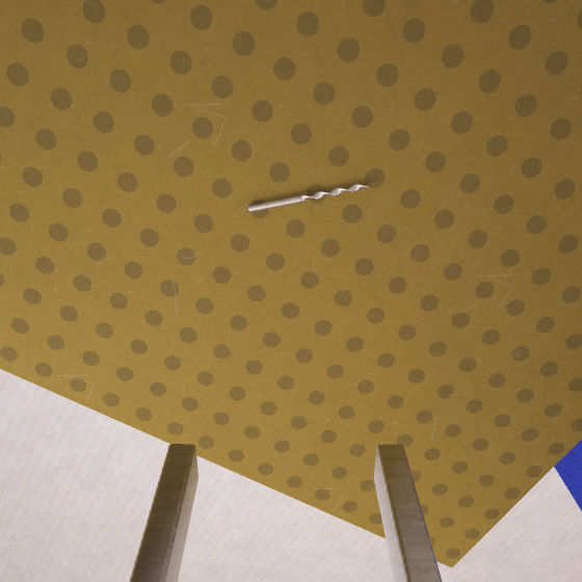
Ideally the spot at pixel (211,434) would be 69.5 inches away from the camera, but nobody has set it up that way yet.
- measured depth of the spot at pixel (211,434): 14.3 inches
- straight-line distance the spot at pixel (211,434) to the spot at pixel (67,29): 10 inches
